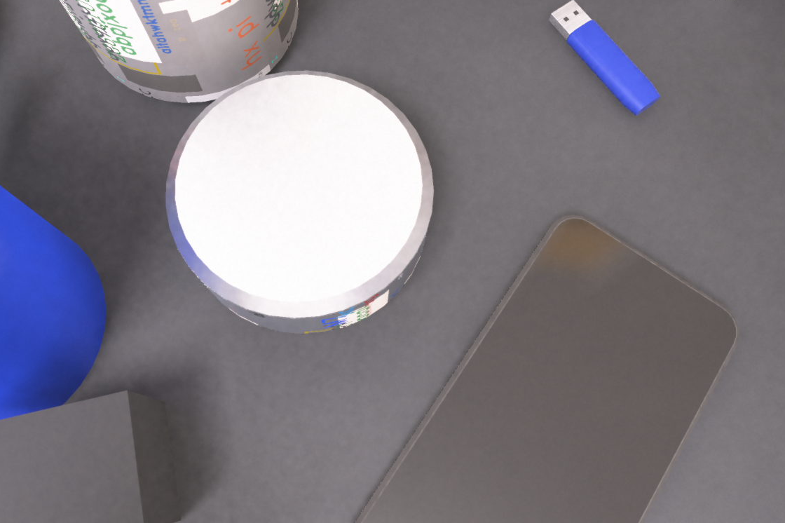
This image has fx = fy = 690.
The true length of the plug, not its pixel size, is 54 millimeters.
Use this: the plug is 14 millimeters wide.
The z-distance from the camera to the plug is 272 millimeters.
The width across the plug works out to 14 millimeters.
